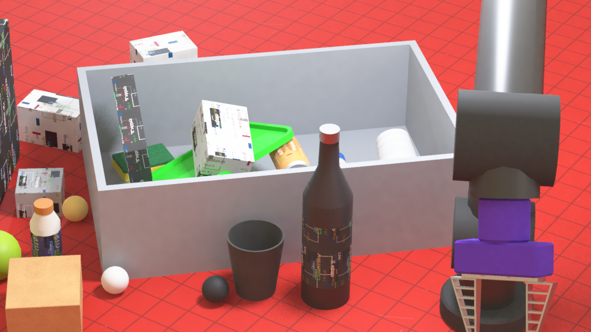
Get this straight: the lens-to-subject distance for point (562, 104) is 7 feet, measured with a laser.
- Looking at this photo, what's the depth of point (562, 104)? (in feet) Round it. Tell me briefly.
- 7 feet from the camera.
